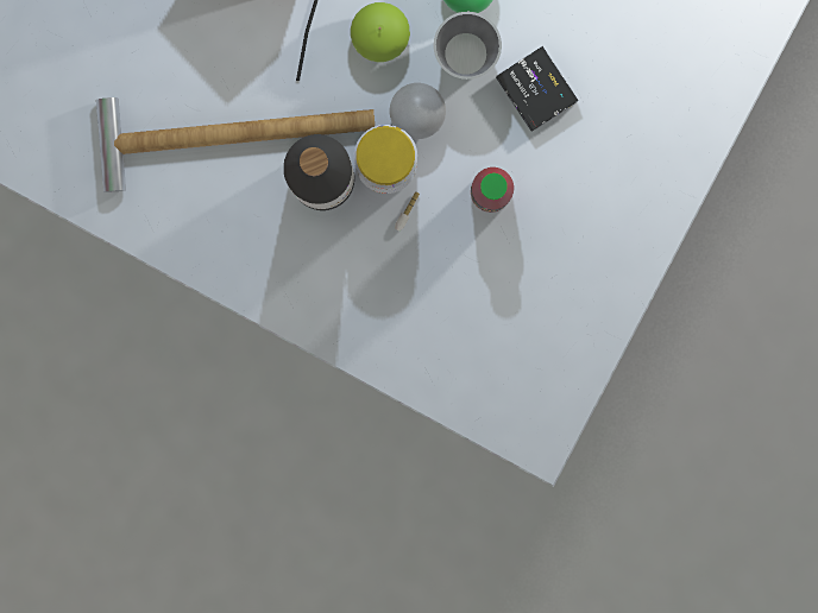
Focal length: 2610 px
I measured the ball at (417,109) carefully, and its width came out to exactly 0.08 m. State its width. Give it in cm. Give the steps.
Physical size: about 8.0 cm (as stated)
Answer: 8.0 cm
